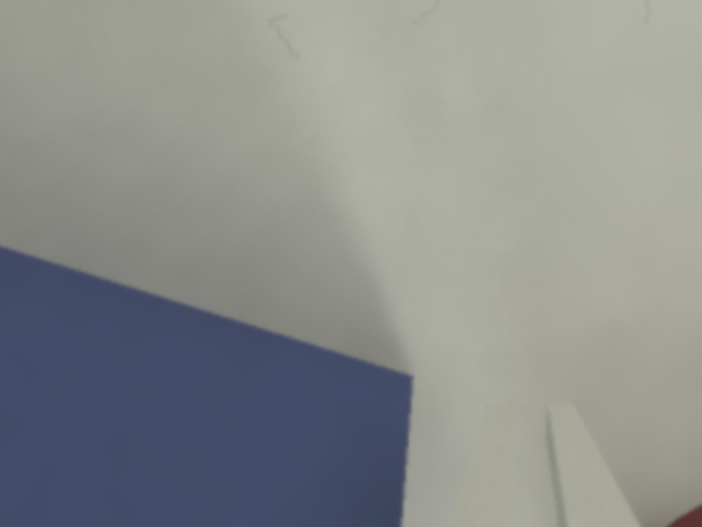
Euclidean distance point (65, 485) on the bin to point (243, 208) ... 0.059 m
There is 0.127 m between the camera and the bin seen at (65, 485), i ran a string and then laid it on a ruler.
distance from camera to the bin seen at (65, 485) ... 0.127 m
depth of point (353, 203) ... 0.165 m
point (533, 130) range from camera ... 0.156 m
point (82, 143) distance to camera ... 0.166 m
